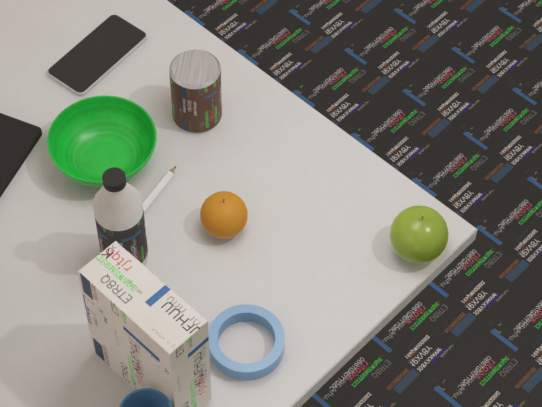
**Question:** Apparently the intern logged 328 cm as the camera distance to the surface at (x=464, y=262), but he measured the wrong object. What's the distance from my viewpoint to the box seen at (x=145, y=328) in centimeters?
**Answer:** 150 cm

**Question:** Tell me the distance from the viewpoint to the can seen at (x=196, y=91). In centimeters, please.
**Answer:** 184 cm

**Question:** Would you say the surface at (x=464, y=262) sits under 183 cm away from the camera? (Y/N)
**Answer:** N

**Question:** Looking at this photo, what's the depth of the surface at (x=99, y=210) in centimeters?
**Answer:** 167 cm

